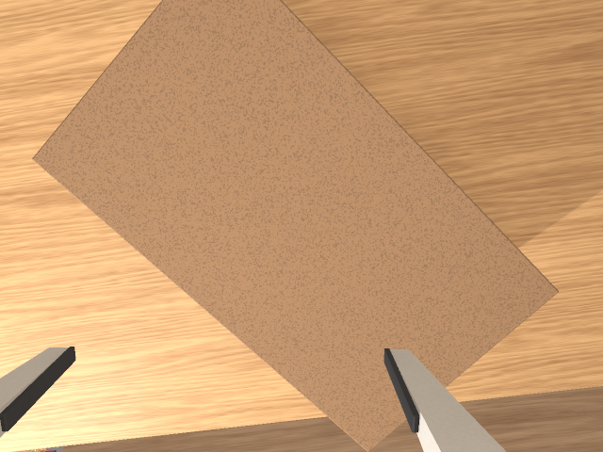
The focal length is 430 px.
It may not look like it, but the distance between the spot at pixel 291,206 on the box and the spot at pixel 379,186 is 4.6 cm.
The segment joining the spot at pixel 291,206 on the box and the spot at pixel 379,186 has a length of 4.6 cm.
